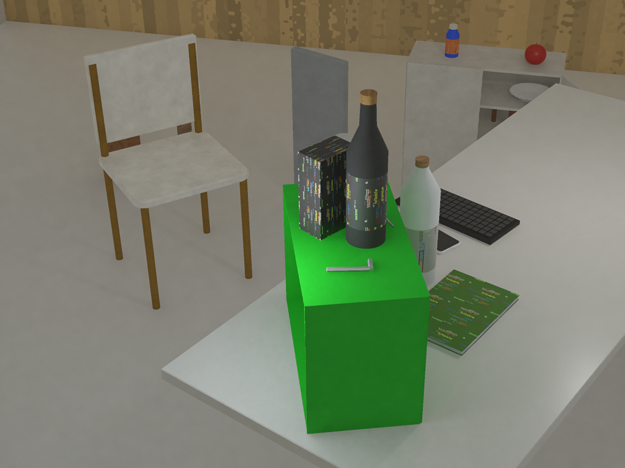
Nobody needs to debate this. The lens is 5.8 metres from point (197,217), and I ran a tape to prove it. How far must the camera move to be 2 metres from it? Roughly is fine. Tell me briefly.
That would be 3.8 metres.
